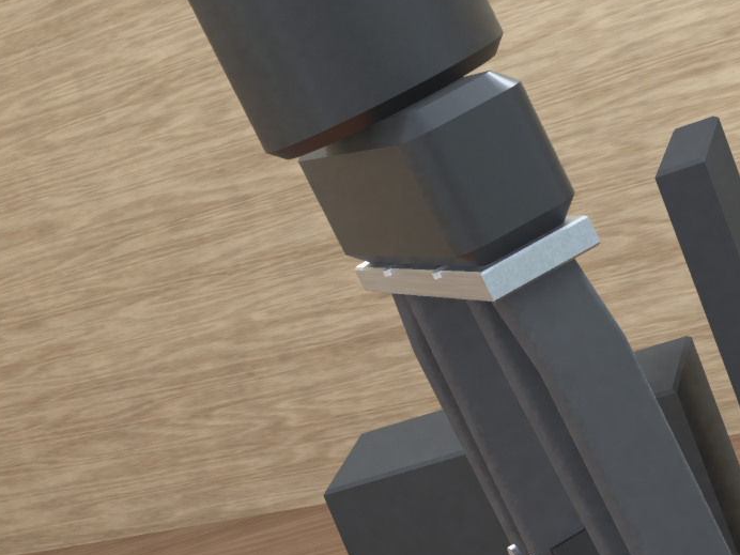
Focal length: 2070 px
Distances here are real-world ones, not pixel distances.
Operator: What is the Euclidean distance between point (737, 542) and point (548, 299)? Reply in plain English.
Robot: Between point (737, 542) and point (548, 299), the distance is 180.6 cm.
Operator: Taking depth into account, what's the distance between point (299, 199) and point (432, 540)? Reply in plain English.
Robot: Taking depth into account, point (299, 199) and point (432, 540) are 112.8 cm apart.
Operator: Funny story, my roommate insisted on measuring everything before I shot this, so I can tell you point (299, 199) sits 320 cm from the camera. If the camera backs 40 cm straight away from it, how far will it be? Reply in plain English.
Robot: That would be 360 cm.
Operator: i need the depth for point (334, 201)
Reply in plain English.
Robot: Along the camera's viewing axis, point (334, 201) is 42.6 cm out.
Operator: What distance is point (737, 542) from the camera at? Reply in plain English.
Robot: Point (737, 542) sits 210.9 cm from the camera.
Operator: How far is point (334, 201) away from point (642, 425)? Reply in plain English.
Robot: Going straight from point (334, 201) to point (642, 425) covers 8.9 cm.
